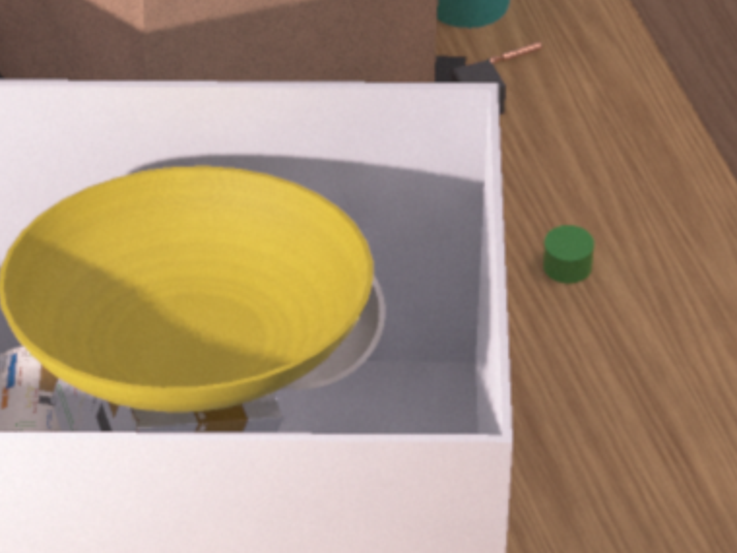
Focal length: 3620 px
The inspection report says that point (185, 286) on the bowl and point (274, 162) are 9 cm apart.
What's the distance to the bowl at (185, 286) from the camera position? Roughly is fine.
approximately 187 cm
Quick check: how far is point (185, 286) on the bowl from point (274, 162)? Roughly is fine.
9 cm
